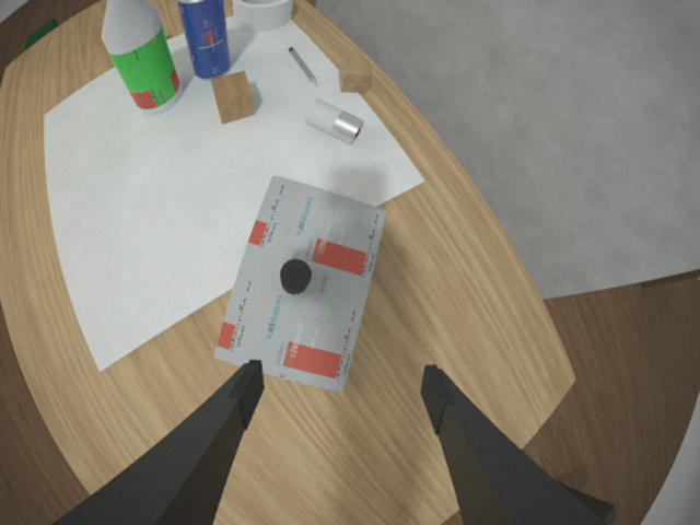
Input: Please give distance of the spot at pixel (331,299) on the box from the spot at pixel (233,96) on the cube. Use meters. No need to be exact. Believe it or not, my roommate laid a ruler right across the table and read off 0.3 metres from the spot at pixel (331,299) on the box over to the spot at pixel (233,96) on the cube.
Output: Based on your figure, 0.3 metres.
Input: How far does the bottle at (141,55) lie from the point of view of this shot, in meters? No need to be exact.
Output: That's 0.25 metres.
